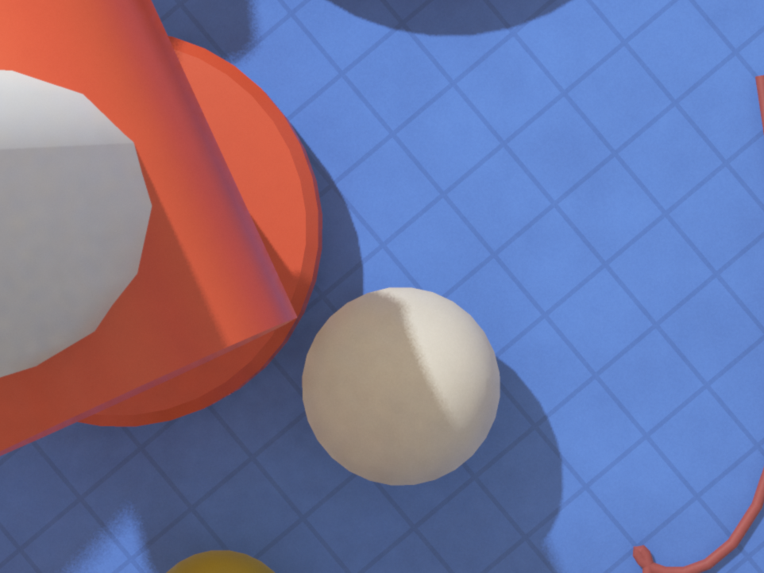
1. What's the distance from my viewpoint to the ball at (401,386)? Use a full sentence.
Seen from the camera, the ball at (401,386) lies at a depth of 901 millimetres.
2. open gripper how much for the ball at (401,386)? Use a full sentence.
The width across the ball at (401,386) works out to 65 millimetres.
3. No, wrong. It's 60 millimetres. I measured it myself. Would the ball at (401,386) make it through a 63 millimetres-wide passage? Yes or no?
Yes.
